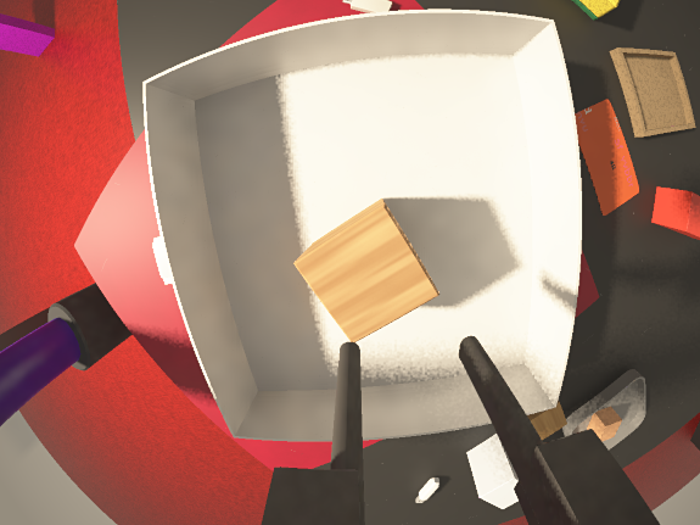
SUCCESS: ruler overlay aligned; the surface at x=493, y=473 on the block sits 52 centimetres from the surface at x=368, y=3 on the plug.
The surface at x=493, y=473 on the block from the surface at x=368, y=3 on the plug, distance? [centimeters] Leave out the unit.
52

